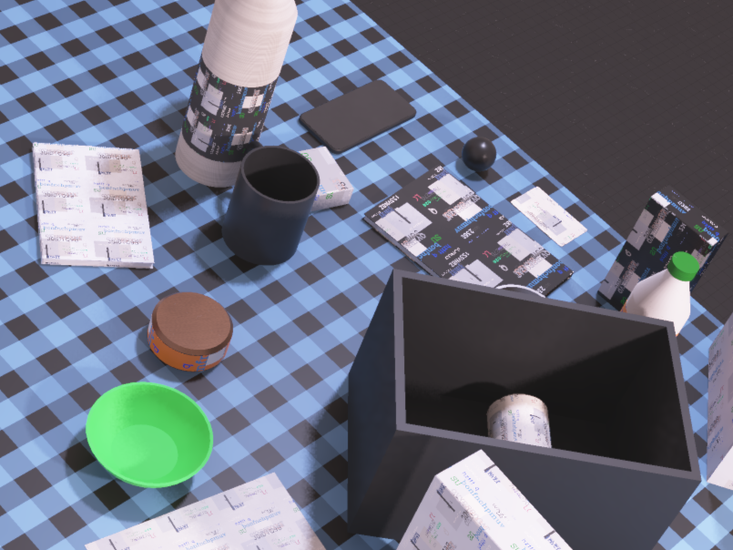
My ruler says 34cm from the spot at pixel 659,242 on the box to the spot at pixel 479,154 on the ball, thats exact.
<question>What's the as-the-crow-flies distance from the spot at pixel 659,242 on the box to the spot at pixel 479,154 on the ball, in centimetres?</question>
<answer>In the real scene, the spot at pixel 659,242 on the box and the spot at pixel 479,154 on the ball are separated by 34cm, point to point.</answer>
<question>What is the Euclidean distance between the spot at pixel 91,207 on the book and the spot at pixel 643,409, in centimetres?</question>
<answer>The spot at pixel 91,207 on the book and the spot at pixel 643,409 are 80cm apart.</answer>
